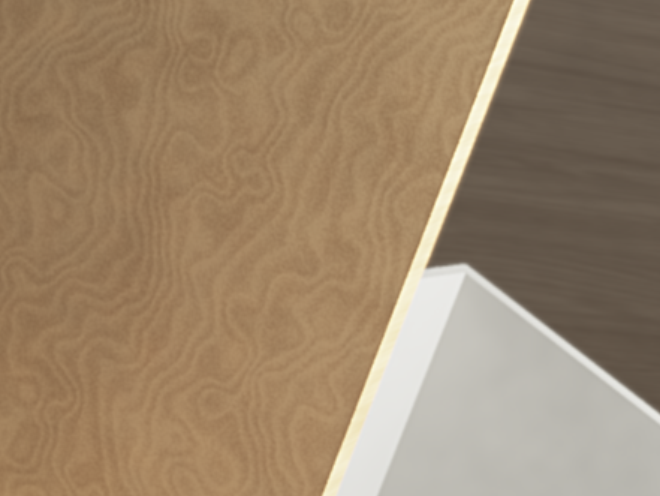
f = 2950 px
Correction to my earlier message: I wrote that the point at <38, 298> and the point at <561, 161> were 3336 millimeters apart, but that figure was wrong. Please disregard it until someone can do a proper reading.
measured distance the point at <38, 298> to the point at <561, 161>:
3736 millimeters
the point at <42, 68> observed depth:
695 millimeters
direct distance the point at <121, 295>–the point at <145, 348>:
14 millimeters
